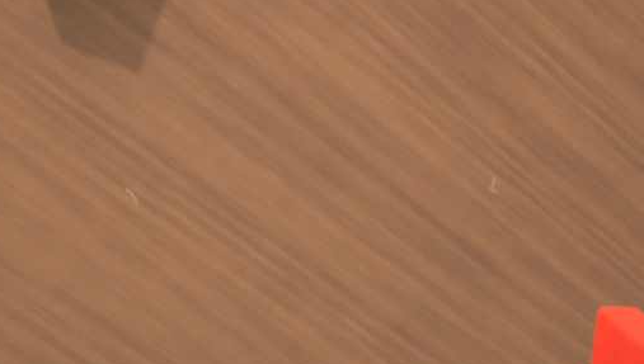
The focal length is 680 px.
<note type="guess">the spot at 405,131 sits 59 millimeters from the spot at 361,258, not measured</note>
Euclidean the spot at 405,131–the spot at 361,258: 51 millimeters
